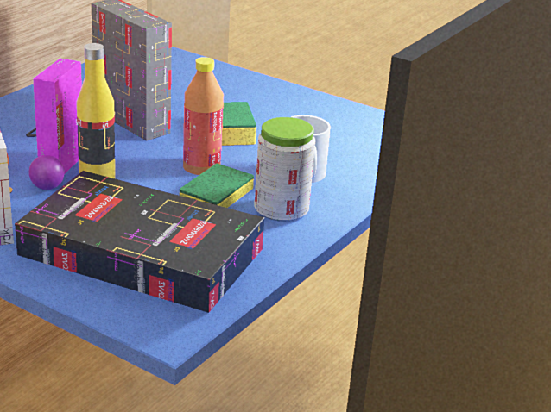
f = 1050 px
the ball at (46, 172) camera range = 167 centimetres
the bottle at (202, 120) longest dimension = 20 centimetres
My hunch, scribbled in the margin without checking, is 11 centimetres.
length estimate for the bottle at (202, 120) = 20 centimetres
